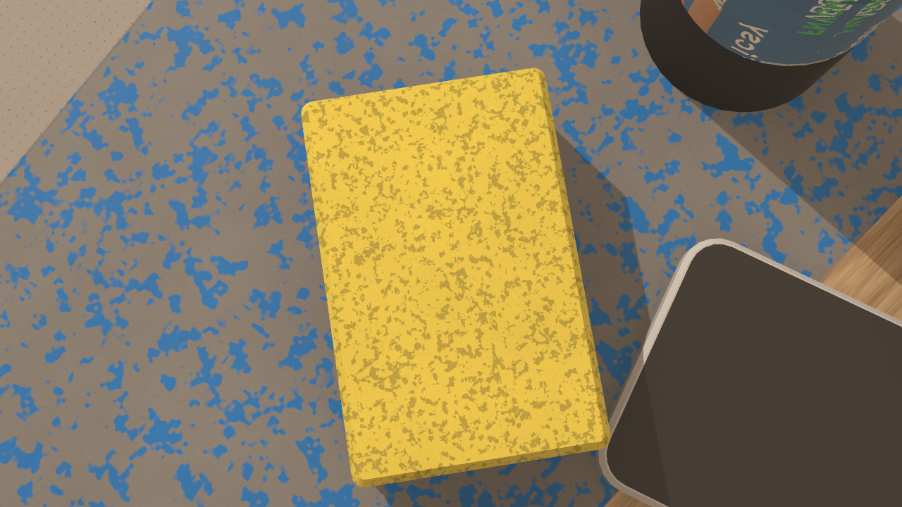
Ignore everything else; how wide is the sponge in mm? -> approx. 65 millimetres
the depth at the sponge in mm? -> approx. 250 millimetres
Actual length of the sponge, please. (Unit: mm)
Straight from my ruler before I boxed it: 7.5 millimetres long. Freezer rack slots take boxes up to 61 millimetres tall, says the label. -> About 99 millimetres, going by the photo. Is 7.5 millimetres a typo?
